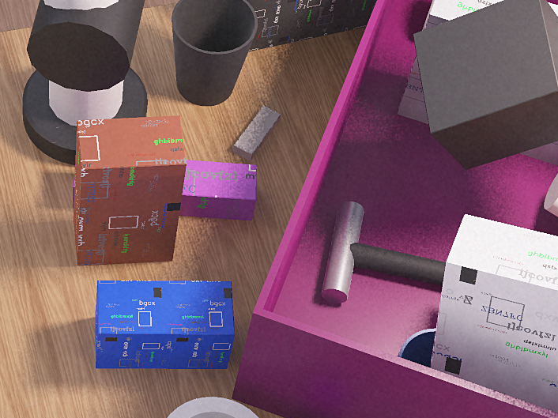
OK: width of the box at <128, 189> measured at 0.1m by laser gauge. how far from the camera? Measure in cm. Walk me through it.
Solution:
Physical size = 10.0 cm (from the question)
Endpoints: (74, 193), (182, 188)
Size in pixels = sqrt((182 - 74)^2 + (193 - 188)^2) = 108 px
Focal length: about 1480 px
Distance from the camera = focal length * physical size / size in pixels = 1480 * 10.0 / 108 = 137.0 cm
